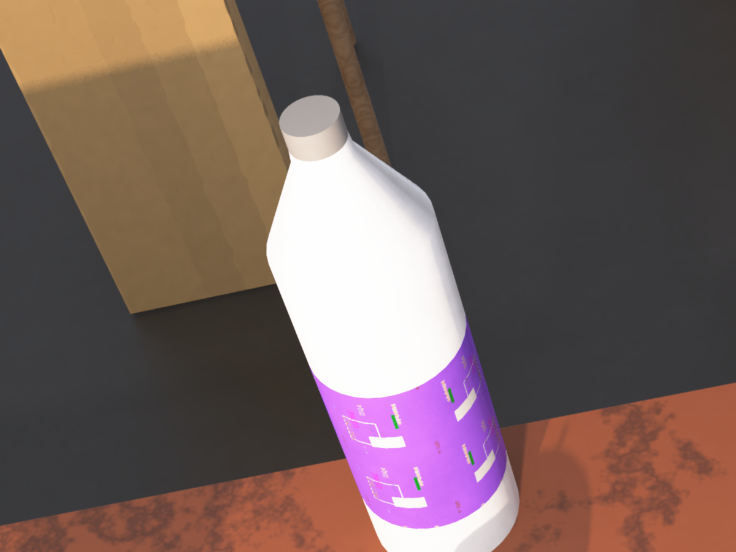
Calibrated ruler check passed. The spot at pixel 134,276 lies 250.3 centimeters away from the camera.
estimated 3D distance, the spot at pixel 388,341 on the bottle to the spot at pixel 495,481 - 15 centimeters
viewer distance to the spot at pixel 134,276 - 250.3 centimeters
